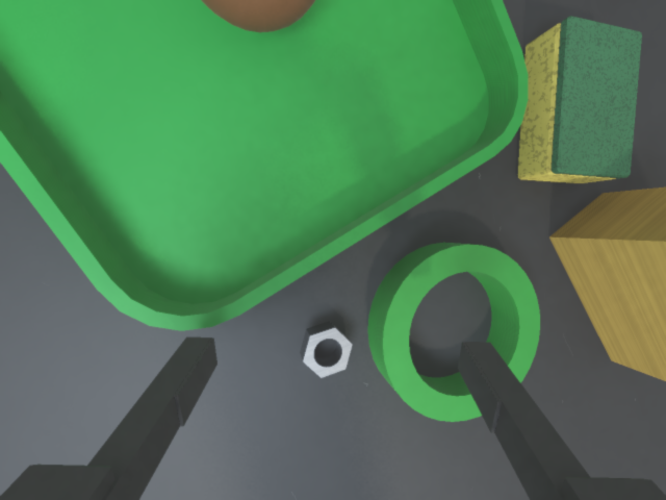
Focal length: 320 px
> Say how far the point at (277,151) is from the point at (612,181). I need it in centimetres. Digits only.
25
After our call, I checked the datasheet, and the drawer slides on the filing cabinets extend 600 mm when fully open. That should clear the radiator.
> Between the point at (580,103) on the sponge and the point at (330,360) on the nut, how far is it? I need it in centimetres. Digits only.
21.2
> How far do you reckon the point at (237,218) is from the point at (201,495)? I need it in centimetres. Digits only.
16
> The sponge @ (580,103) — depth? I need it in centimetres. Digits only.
18.7
